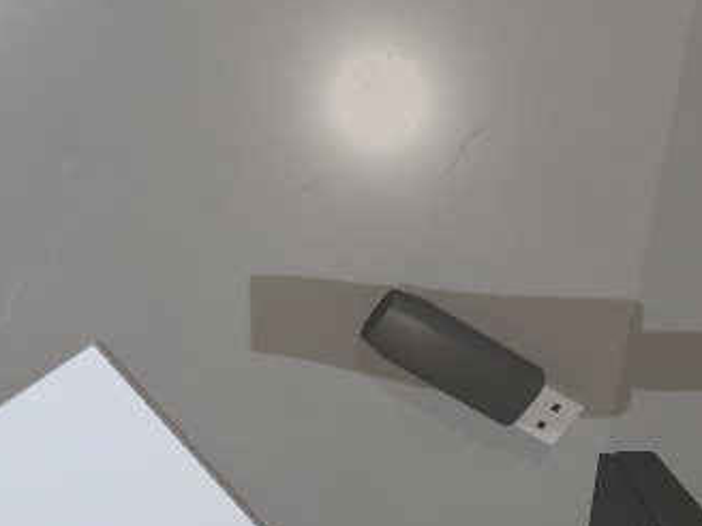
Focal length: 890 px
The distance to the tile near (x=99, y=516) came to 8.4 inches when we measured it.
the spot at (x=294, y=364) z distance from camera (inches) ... 8
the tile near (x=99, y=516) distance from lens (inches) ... 8.4
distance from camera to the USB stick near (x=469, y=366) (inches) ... 7.7
